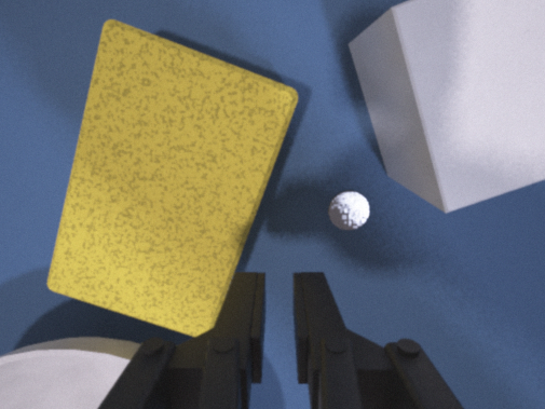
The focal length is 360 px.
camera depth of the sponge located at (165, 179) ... 5 inches
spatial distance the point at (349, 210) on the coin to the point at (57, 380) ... 7 inches
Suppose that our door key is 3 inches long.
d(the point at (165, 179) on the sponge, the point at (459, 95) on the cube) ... 4 inches
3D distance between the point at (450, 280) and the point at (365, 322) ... 2 inches
